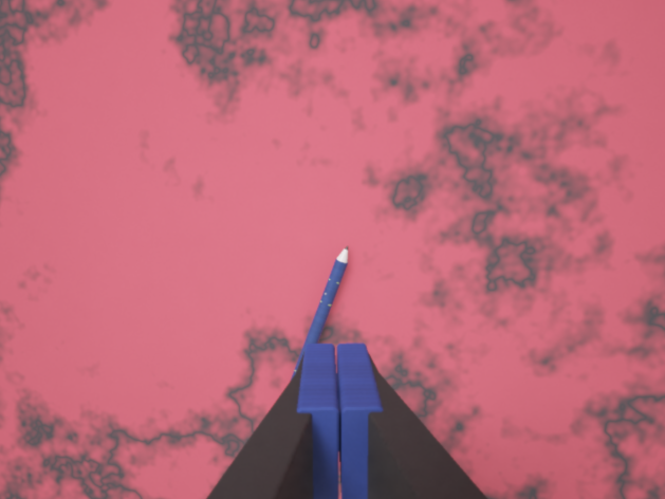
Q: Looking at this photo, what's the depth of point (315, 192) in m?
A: 0.233 m.
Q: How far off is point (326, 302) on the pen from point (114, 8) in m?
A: 0.2 m.
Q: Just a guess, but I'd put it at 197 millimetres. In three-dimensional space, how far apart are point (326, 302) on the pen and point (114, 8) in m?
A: 0.2 m.
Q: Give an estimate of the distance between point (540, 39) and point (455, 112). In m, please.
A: 0.052 m.
